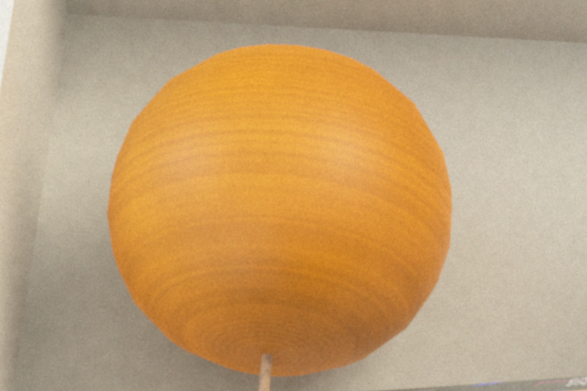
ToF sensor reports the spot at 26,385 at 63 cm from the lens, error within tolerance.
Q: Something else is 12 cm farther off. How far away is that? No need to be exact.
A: 75 cm
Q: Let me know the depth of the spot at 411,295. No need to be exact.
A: 59 cm
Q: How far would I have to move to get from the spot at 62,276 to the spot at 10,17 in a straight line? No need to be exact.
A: 8 cm
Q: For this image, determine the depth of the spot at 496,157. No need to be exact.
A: 66 cm
